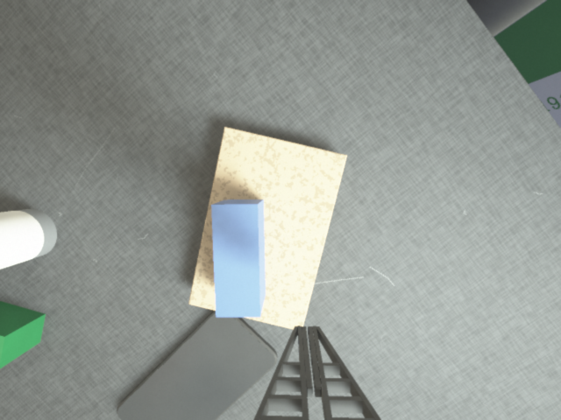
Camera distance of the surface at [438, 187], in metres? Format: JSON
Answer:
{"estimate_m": 0.259}
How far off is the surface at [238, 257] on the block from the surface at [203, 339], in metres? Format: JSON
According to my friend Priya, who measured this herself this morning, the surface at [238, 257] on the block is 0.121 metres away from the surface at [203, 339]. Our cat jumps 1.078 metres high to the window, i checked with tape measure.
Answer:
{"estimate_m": 0.121}
